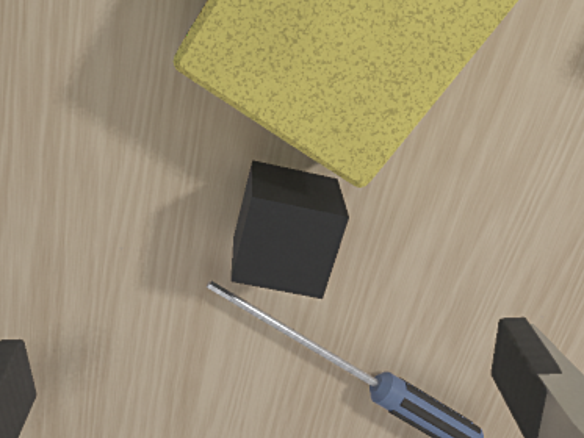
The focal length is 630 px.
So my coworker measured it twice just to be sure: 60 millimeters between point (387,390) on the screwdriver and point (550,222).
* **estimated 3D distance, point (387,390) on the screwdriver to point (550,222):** 60 millimeters
